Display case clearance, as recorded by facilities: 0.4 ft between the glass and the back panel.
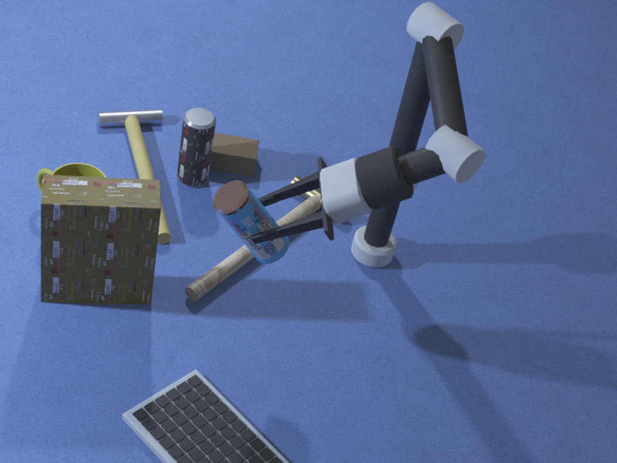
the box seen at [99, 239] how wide The box seen at [99, 239]: about 0.5 ft.
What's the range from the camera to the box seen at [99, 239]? Roughly 5.1 ft from the viewpoint.
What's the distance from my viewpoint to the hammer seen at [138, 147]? Looks like 6.1 ft.
